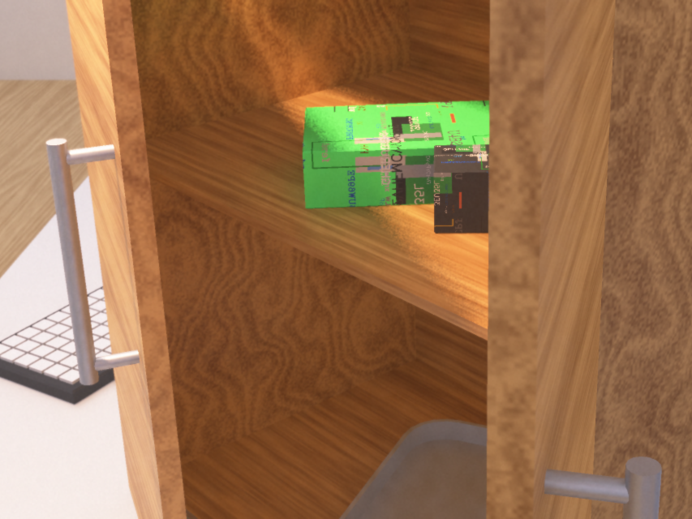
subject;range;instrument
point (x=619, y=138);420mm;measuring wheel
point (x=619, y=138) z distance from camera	420mm
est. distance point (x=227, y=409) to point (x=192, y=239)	114mm
